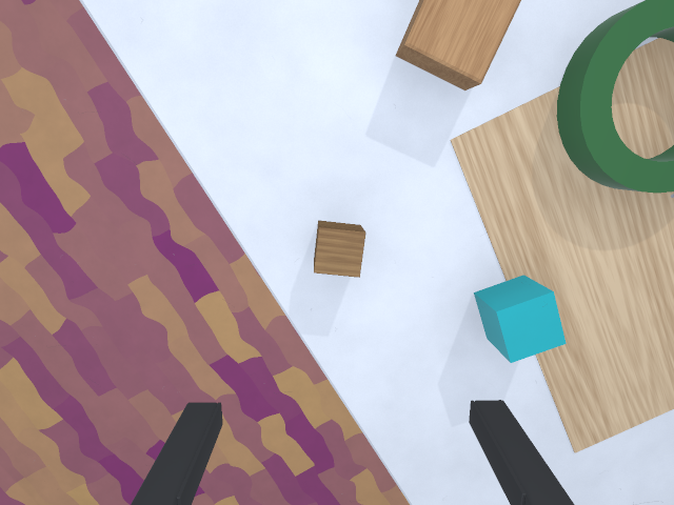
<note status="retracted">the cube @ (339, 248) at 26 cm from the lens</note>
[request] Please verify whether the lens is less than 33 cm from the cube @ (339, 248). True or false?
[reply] True
